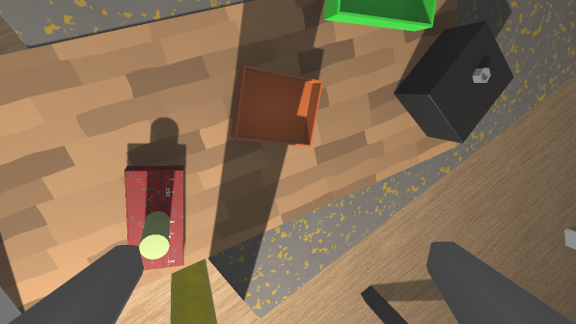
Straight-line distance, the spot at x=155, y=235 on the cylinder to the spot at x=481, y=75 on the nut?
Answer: Roughly 465 mm.
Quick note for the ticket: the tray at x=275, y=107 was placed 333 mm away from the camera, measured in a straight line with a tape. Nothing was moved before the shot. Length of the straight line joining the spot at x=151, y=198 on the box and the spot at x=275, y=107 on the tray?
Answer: Roughly 171 mm.
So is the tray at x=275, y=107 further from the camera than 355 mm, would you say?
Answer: No.
